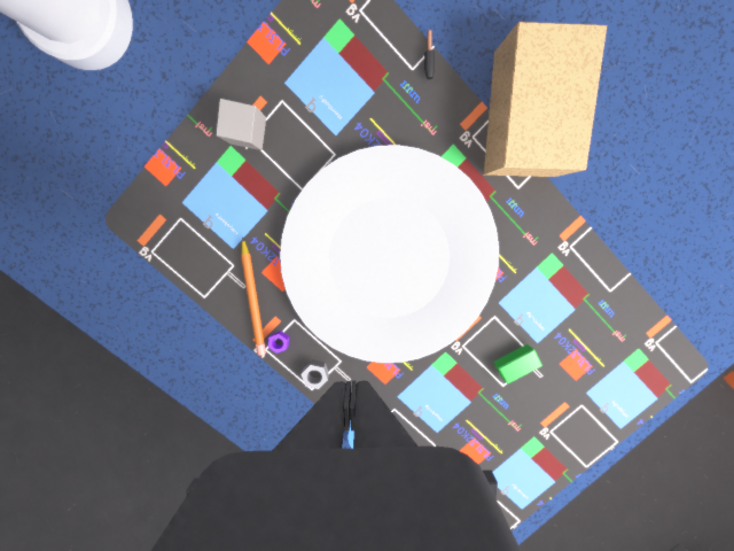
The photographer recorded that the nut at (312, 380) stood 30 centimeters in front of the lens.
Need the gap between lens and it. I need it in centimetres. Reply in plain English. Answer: The depth of the nut at (312, 380) is 30 centimetres.
